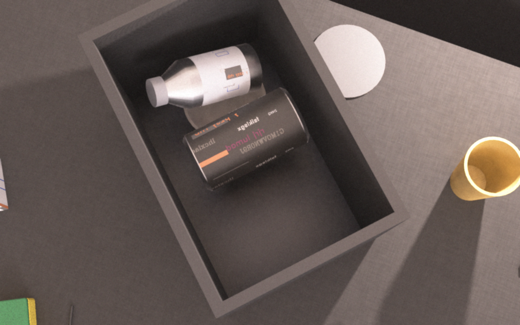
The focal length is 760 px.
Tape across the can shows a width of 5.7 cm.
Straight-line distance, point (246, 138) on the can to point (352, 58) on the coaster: 21.6 cm.
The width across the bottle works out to 4.7 cm.
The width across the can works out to 5.7 cm.
